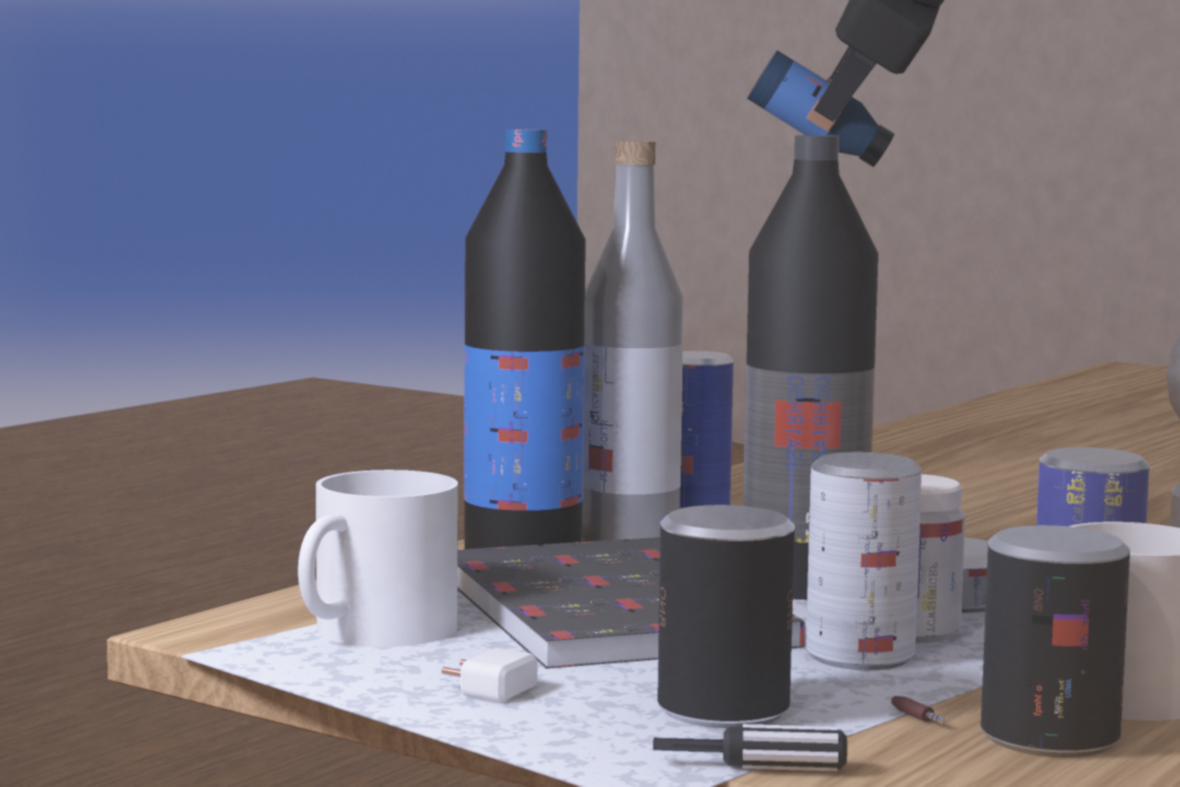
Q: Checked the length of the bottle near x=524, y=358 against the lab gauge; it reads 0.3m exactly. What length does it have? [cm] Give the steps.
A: Physical size = 30.0 cm, as given
There's nothing to calculate: the length is 30.0 cm.
